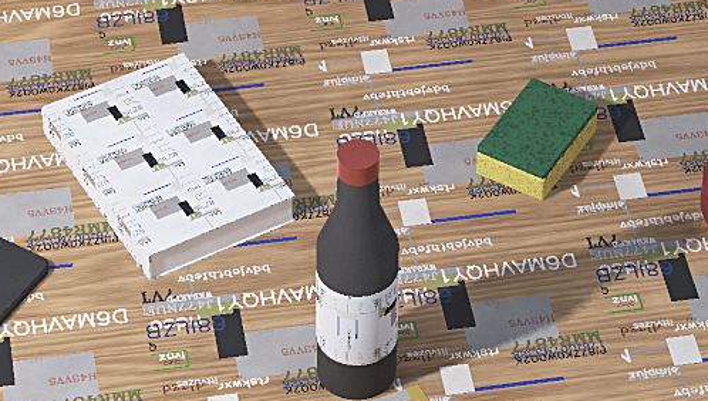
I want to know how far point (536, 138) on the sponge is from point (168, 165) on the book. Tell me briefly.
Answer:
0.29 m or so.
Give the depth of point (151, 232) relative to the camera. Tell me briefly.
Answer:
2.25 m.
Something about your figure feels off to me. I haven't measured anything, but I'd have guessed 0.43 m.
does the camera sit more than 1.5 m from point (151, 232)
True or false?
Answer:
true
